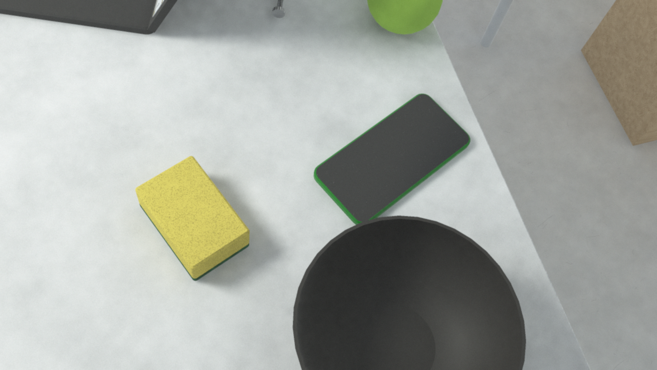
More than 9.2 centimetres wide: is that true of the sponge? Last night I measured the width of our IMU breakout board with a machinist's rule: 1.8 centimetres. nope
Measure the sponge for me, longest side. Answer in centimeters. 9.9
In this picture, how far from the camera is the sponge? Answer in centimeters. 63.2
